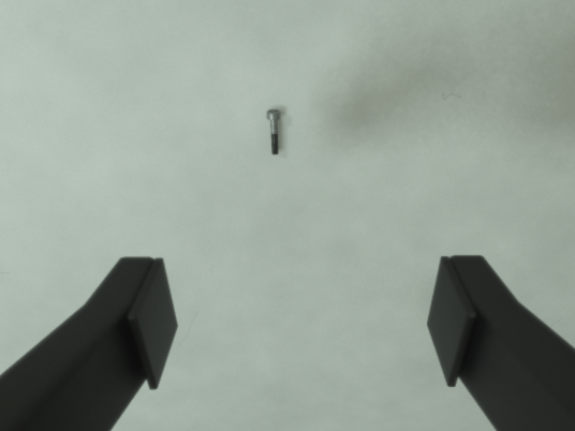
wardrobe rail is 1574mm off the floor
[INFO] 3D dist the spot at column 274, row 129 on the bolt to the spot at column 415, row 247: 95mm
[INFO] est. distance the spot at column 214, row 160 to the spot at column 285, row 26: 64mm
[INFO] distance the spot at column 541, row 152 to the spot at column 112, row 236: 204mm
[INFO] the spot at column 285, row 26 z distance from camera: 157mm
